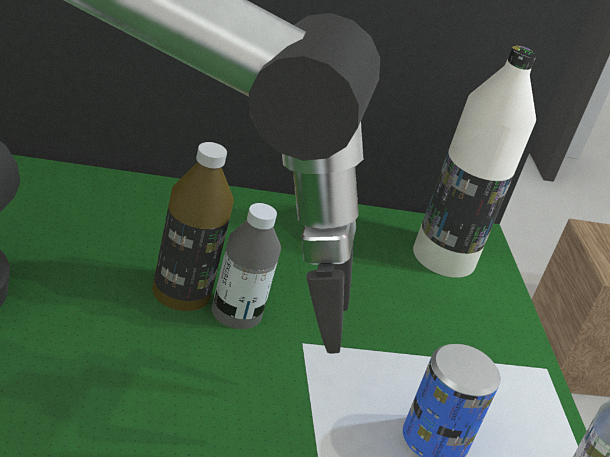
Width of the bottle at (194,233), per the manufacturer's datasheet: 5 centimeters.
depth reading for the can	78 centimeters
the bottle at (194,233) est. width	5 centimeters
